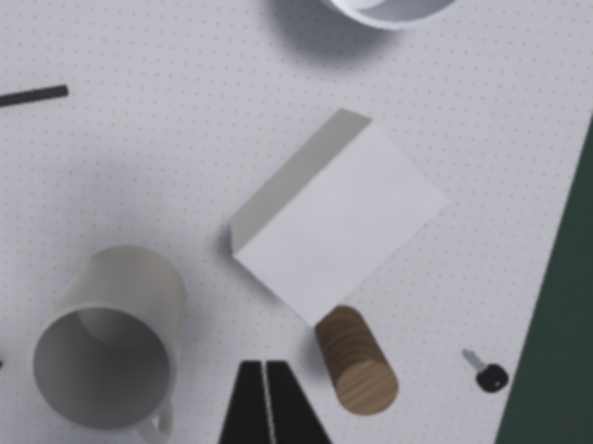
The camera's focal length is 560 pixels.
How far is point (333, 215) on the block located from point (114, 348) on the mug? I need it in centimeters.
Roughly 18.9cm.

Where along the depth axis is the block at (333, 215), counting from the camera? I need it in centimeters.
Roughly 28.7cm.

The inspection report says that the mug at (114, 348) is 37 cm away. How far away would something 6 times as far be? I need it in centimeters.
222cm.

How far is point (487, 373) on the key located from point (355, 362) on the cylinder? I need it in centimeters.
Roughly 14.1cm.

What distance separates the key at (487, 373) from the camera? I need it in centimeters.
Roughly 41.4cm.

